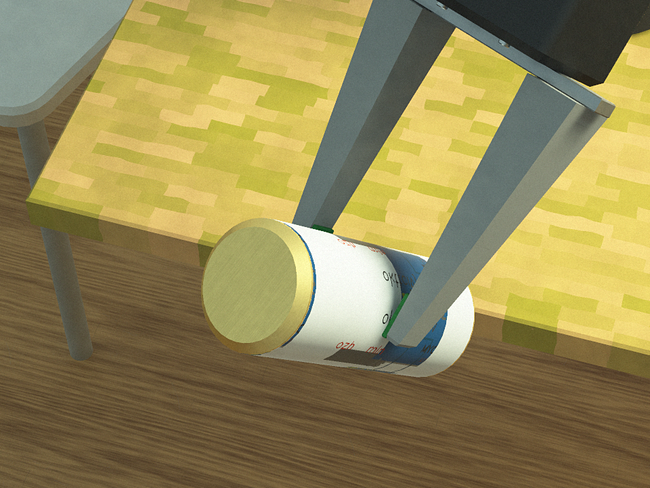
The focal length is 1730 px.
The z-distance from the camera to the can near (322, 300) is 65.9 centimeters.
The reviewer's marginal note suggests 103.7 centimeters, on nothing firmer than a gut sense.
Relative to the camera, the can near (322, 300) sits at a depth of 65.9 centimeters.
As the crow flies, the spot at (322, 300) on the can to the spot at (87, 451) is 140.7 centimeters.
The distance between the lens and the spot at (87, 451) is 202 centimeters.
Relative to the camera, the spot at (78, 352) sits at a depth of 208.1 centimeters.
